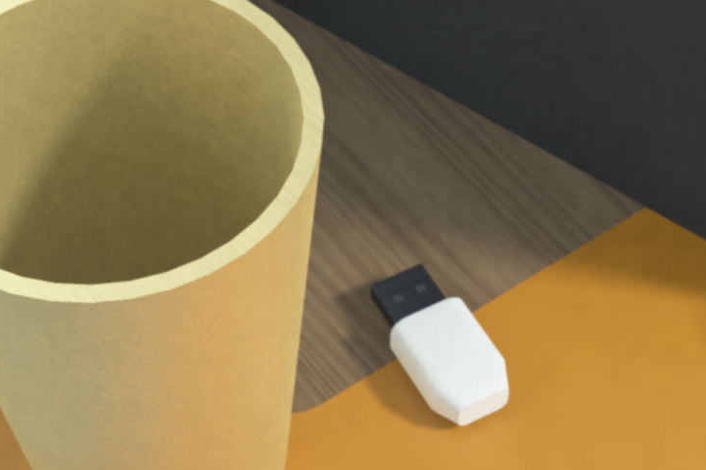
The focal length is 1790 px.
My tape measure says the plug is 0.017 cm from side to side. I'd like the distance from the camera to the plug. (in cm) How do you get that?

0.017 cm can't be right, so I'll go by the picture.
Actual size ≈ 1.7 cm
Edges: (404, 367), (475, 320)
Apparent size = √((475 − 404)² + (367 − 320)²) = 85 px
Distance = focal length × actual size / apparent size = 1790 × 1.7 / 85 = 35.8 cm
